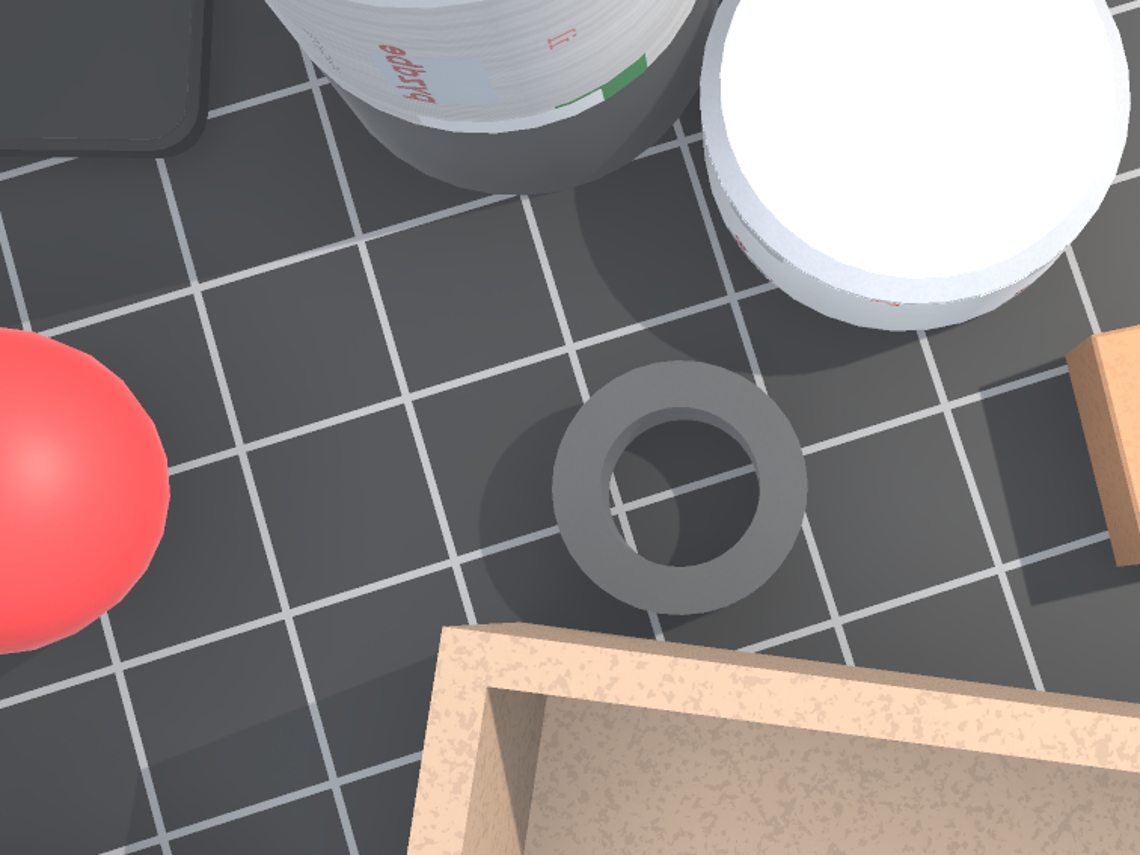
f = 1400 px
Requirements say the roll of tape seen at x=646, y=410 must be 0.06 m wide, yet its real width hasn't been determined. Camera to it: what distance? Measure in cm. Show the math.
True size ≈ 5.0 cm
Endpoints: (589, 577), (769, 398)
Size in pixels = √((769 - 589)² + (577 - 398)²) = 254 px
Depth = focal length × true size / size in pixels = 1400 × 5.0 / 254 = 27.6 cm
